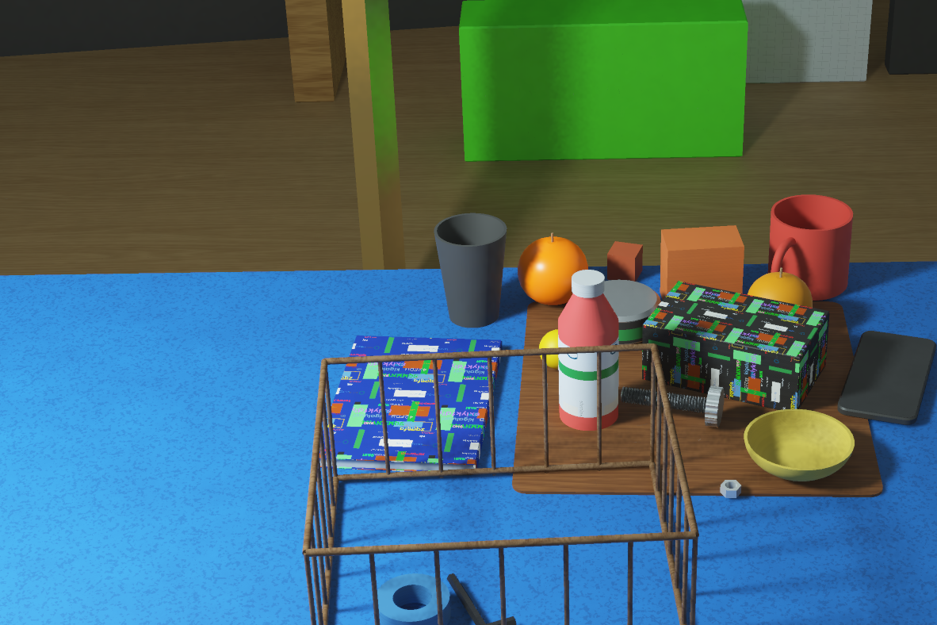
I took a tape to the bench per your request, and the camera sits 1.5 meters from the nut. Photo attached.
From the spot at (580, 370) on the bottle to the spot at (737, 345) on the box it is 0.15 meters.
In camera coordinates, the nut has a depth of 1.5 meters.
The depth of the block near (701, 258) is 1.75 meters.
